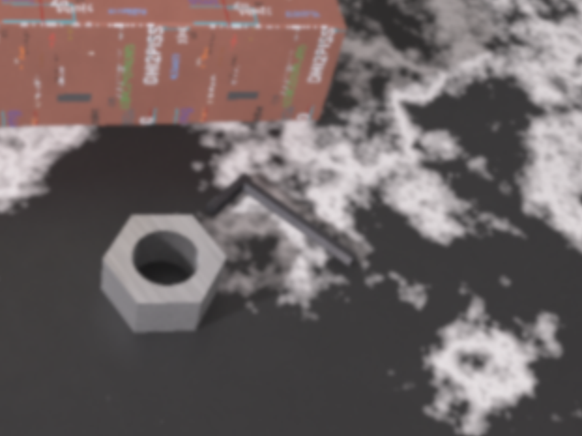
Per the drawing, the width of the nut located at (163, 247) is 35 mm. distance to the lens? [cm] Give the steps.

True span = 3.5 cm (given)
Edge pixels: (103, 273), (221, 273)
Apparent span = 221 − 103 = 118 px
Focal length ≈ 960 px
Depth = focal length × true span / apparent span = 960 × 3.5 / 118 = 28.5 cm
